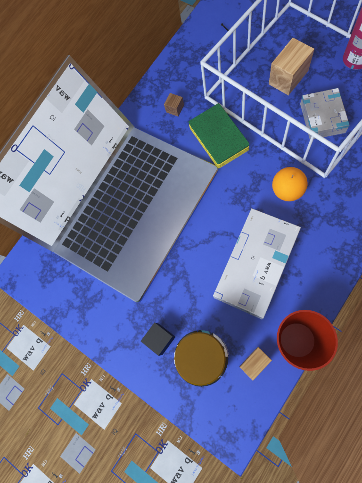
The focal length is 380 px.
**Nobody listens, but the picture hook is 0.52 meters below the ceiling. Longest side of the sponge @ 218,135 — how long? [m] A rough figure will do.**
approx. 0.12 meters

